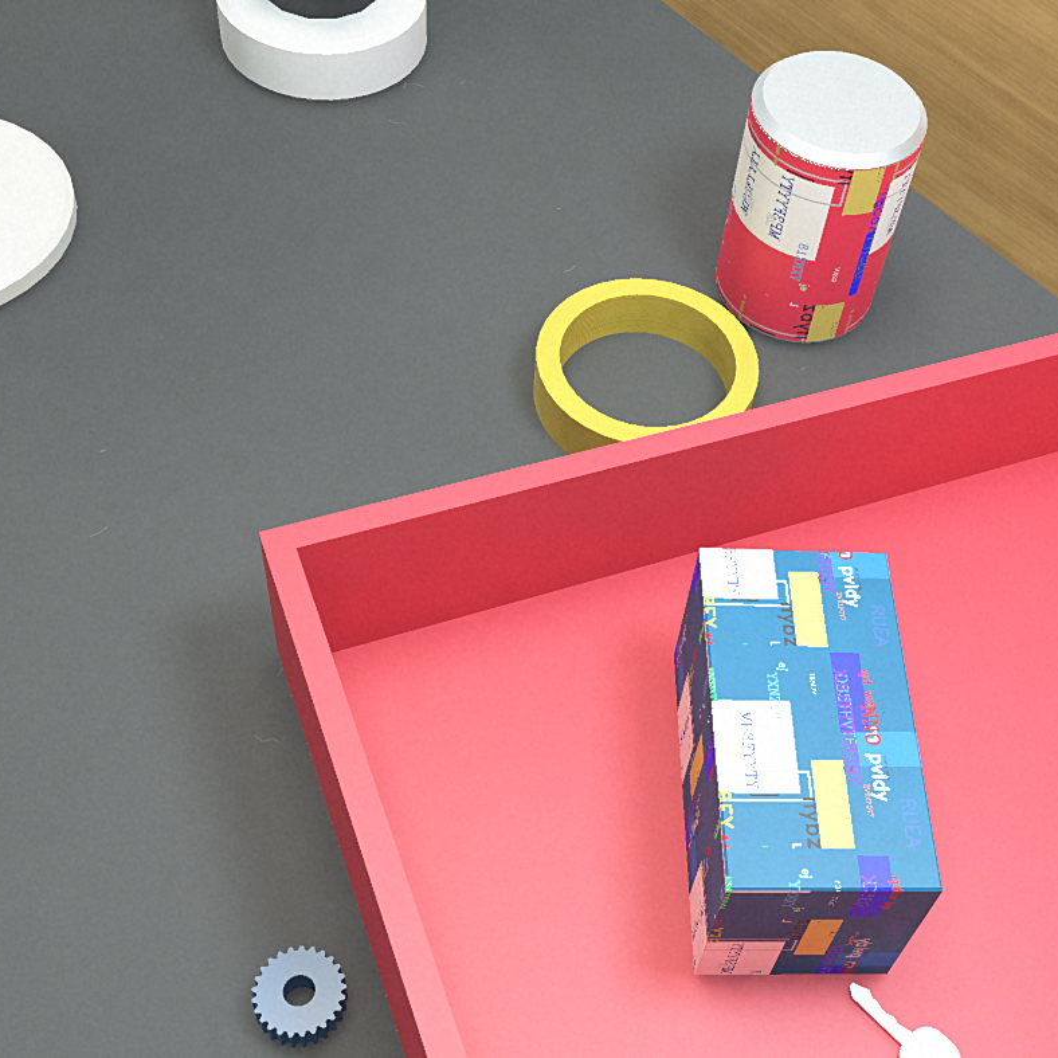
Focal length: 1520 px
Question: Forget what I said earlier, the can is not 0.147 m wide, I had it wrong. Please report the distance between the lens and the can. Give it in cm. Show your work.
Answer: True size ≈ 7.0 cm
Edges: (735, 180), (898, 213)
Apparent size = √((898 − 735)² + (213 − 180)²) = 166 px
Distance = focal length × true size ÷ apparent size = 1520 × 7.0 ÷ 166 = 64.1 cm
